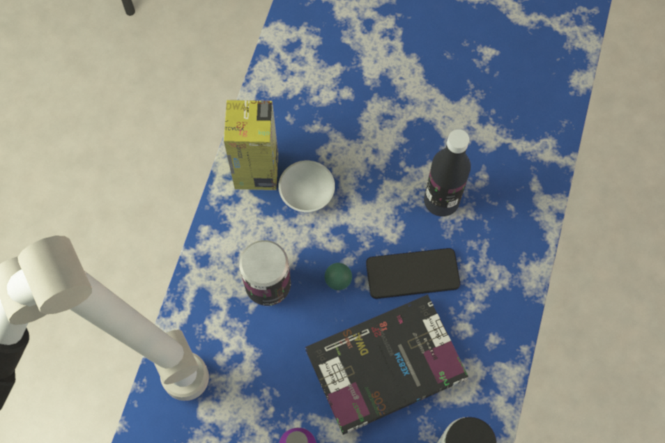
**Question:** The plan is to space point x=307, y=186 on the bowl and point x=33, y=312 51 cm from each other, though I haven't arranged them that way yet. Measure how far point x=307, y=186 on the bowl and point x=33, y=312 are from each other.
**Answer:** approximately 64.3 cm

